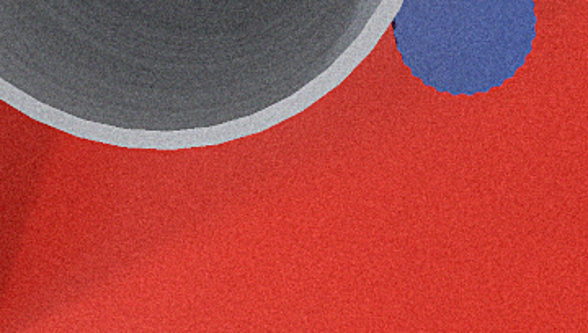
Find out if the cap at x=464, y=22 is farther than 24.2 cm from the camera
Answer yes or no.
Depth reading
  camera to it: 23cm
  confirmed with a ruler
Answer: no
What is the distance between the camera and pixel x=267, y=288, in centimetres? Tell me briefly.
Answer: It's 28.1 cm away.
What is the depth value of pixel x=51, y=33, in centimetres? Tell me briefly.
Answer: Depth: 19 cm.
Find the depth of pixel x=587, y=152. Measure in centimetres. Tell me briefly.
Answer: Depth: 26.4 cm.
